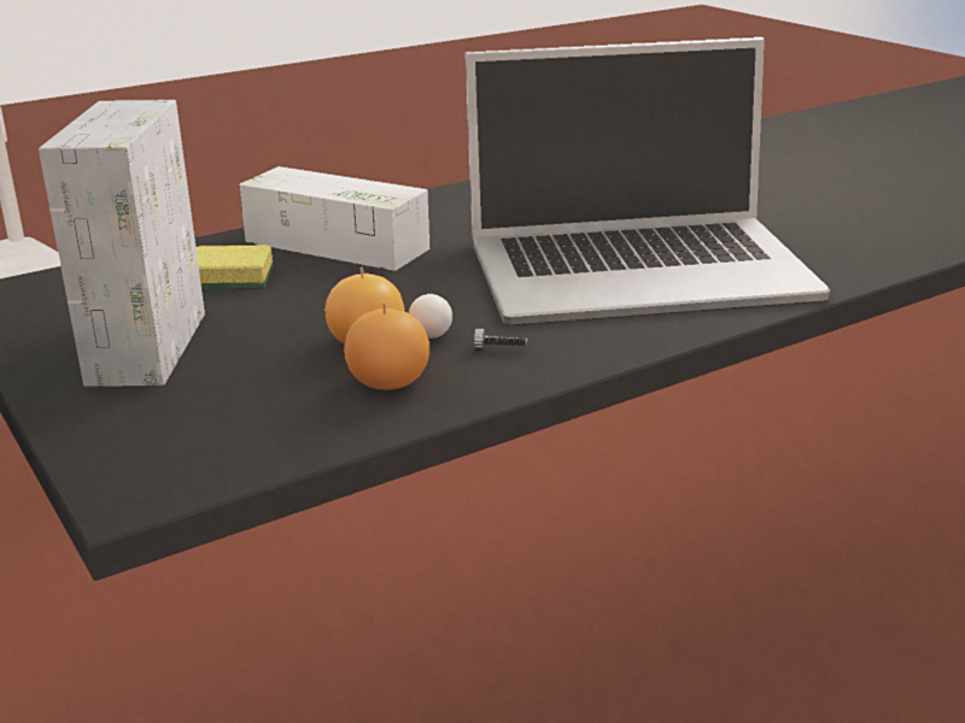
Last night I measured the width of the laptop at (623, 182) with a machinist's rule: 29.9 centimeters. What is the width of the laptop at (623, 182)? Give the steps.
True size ~ 29.9 cm (your figure)
No estimate is needed, so the answer is 29.9 cm.
